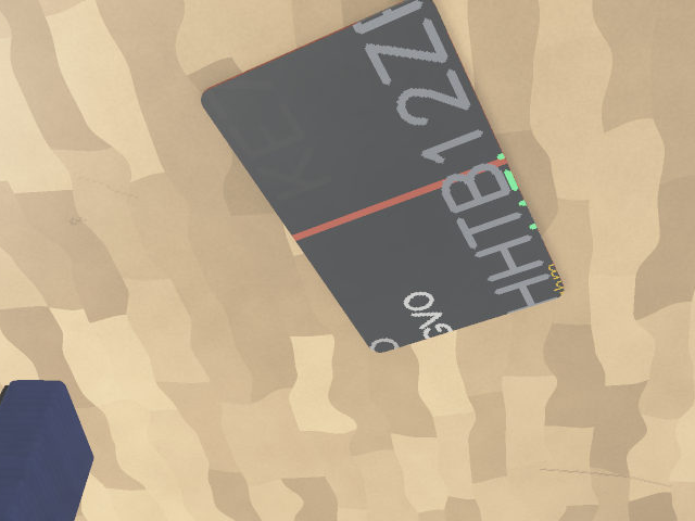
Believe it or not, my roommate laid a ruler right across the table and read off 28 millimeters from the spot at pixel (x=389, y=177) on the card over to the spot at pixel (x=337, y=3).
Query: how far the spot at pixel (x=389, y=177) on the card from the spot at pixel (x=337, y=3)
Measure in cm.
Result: 2.8 centimeters
